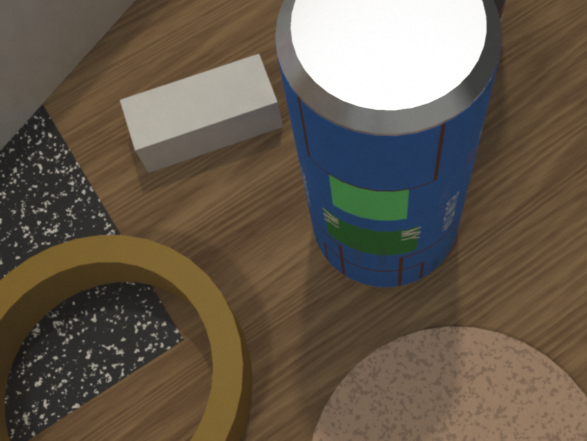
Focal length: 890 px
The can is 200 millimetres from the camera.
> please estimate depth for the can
200 millimetres, as you mentioned.
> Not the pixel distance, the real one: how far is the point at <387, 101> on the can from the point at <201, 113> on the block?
Straight line: 144 millimetres.
